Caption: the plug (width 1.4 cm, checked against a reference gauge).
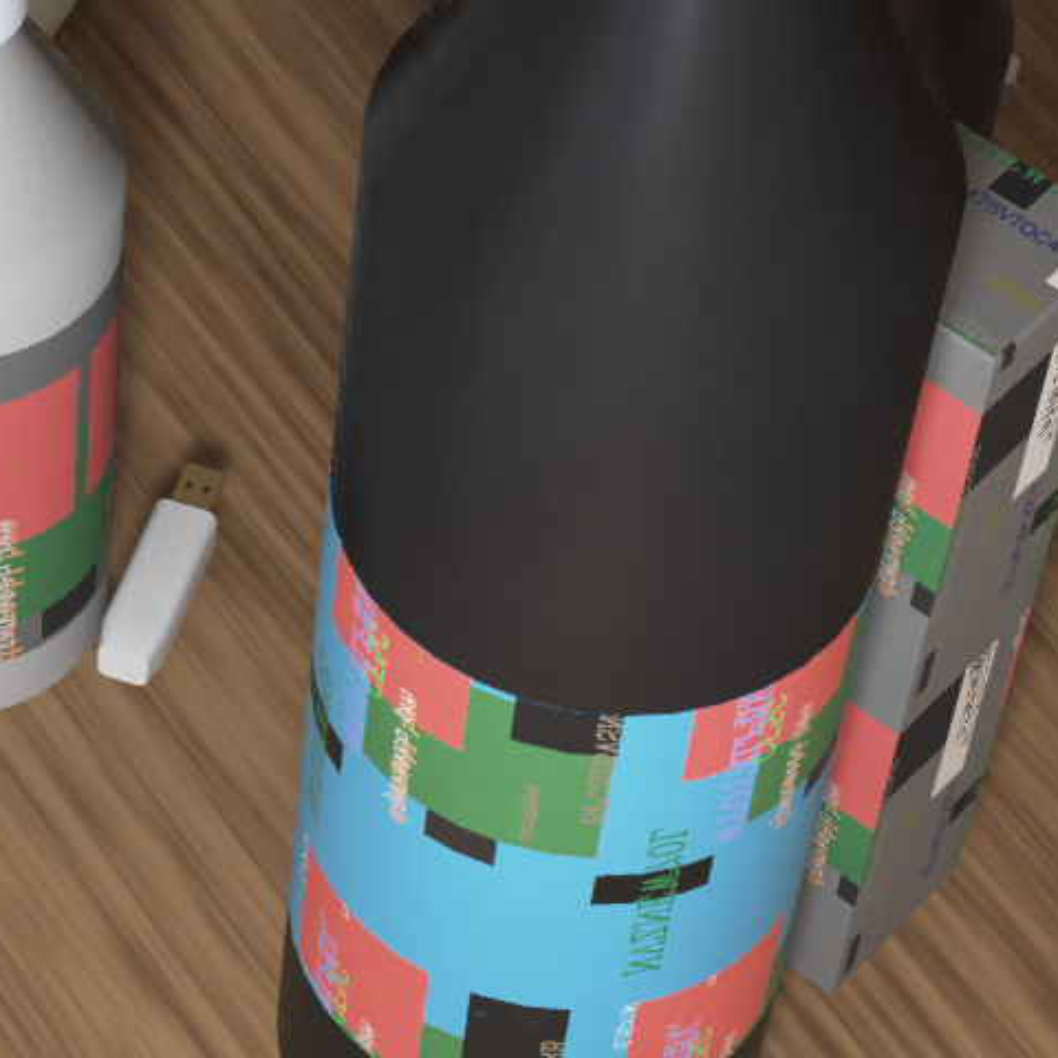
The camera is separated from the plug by 94.2 cm.
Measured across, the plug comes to 1.4 cm.
